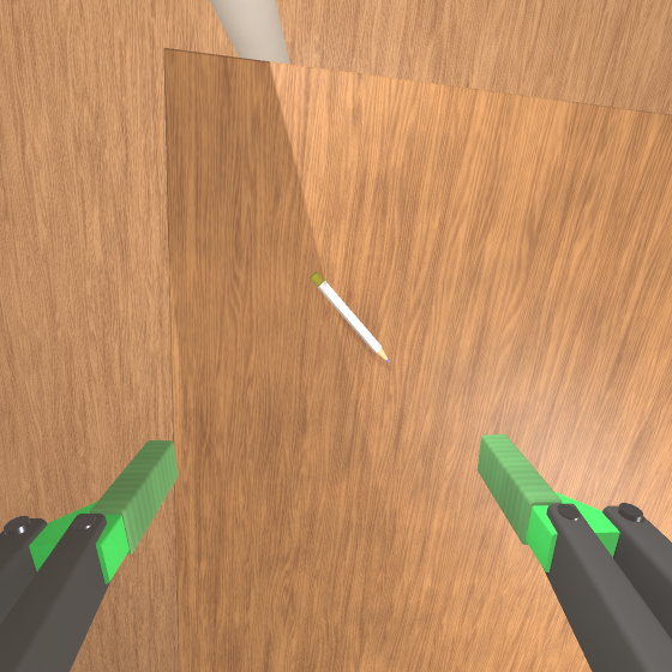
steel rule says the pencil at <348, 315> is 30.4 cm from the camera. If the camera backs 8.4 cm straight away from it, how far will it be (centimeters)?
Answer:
38.8
